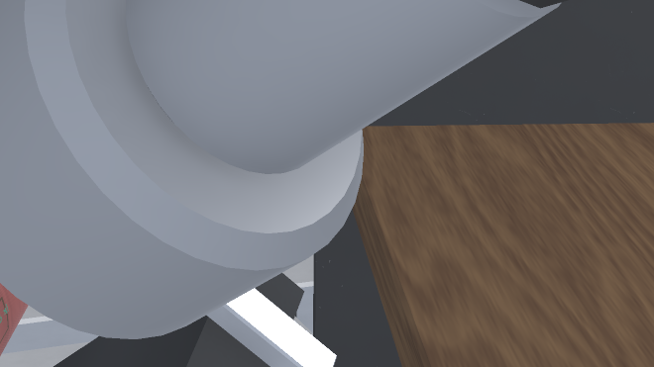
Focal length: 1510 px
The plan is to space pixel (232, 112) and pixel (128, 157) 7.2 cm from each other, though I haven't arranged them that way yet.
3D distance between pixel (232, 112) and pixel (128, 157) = 1.6 cm.
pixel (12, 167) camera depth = 22.4 cm.
